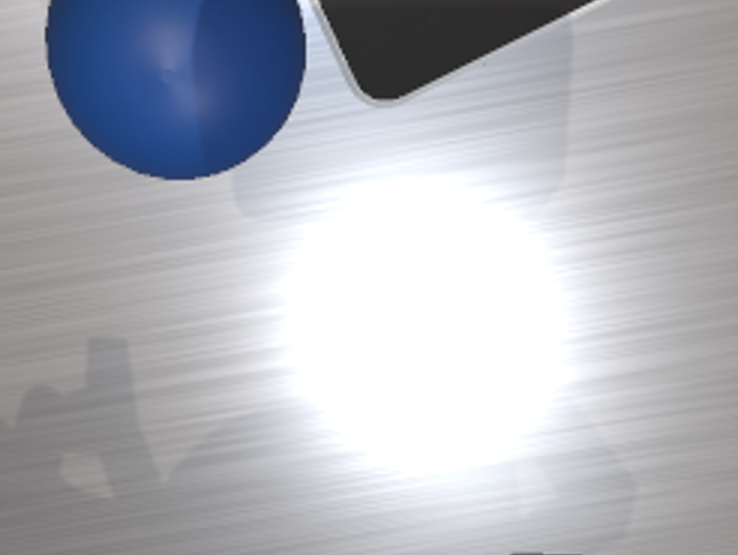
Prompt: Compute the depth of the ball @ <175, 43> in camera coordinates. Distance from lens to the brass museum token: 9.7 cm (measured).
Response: 18 cm

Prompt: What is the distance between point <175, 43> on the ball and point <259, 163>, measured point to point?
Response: 7 cm

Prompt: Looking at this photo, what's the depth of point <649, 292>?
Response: 28 cm

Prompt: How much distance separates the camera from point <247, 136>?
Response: 20 cm

